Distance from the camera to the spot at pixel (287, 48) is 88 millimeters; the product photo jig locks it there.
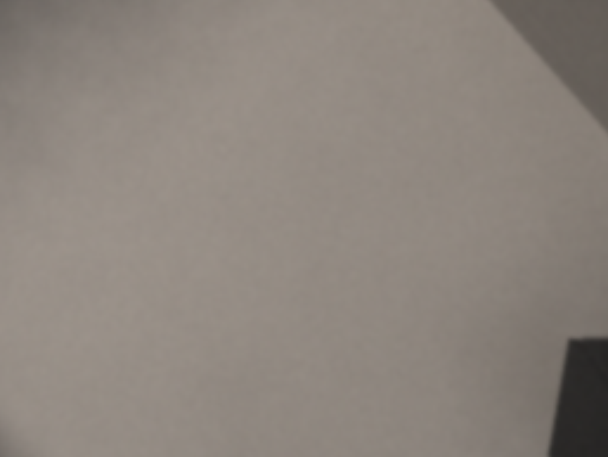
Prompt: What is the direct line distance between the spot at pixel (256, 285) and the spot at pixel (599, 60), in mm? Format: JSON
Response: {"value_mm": 42}

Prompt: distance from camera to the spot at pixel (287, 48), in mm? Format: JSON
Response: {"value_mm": 88}

